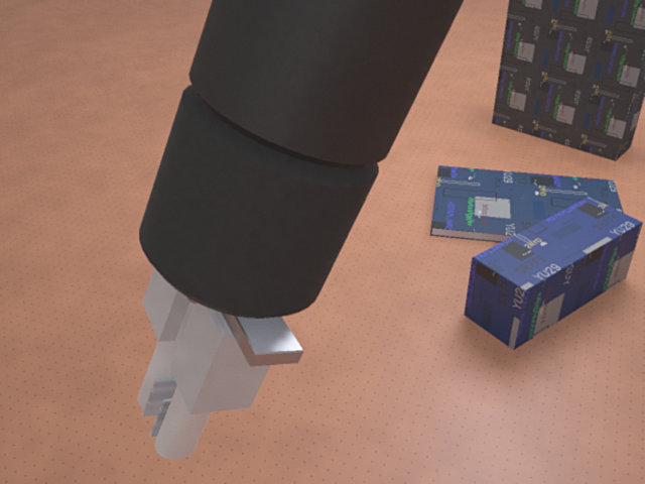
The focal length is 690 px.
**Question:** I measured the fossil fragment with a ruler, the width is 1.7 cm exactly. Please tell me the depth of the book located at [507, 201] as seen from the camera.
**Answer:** Approximately 84.7 cm

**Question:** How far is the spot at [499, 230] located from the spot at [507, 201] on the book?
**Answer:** Approximately 6.8 cm

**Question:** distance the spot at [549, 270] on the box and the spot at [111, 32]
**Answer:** Approximately 112.9 cm

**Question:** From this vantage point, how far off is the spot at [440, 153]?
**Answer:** Approximately 97.6 cm

